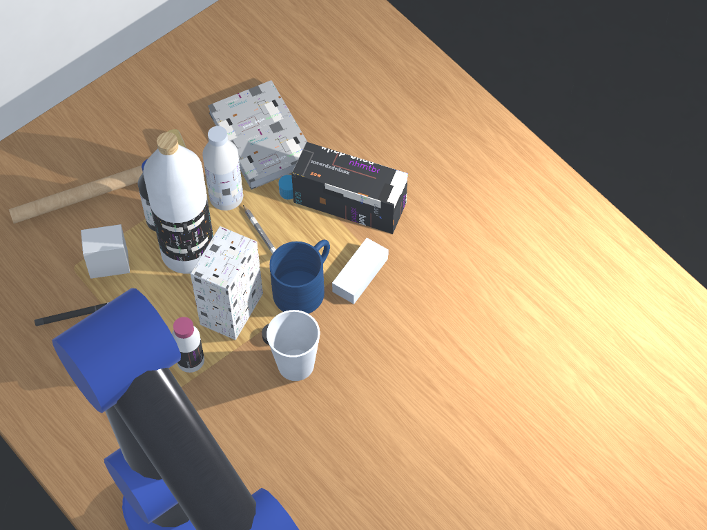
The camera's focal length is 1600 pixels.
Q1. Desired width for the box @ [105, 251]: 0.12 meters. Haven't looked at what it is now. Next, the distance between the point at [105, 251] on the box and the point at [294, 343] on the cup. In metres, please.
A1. A string stretched from the point at [105, 251] on the box to the point at [294, 343] on the cup would measure 0.33 meters.

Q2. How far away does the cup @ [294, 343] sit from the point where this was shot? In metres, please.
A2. The depth of the cup @ [294, 343] is 2.47 meters.

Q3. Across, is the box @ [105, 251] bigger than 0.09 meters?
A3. No

